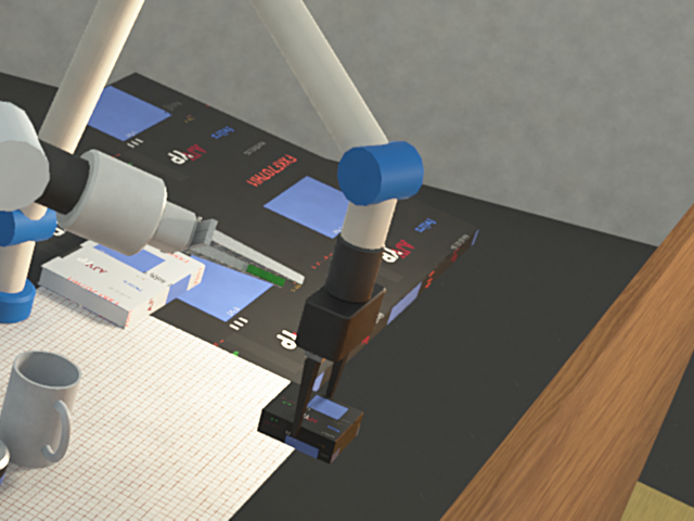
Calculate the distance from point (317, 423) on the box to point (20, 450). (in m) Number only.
0.32
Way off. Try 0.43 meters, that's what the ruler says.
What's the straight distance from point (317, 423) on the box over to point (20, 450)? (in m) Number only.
0.43
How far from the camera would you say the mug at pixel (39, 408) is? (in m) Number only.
2.7
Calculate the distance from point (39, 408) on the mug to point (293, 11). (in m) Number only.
0.65
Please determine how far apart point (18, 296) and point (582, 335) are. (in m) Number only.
3.72
